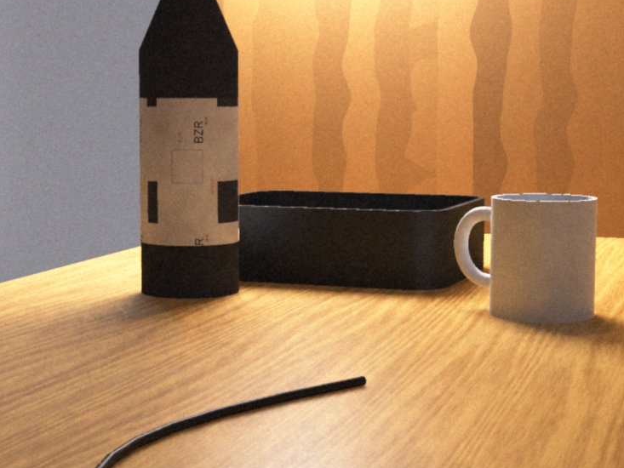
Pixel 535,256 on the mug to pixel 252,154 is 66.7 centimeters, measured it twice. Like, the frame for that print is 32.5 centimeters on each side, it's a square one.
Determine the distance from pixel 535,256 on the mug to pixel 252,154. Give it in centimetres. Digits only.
66.7

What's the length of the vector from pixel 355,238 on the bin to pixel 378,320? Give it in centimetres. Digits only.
15.7

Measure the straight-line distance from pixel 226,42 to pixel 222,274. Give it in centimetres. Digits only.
16.5

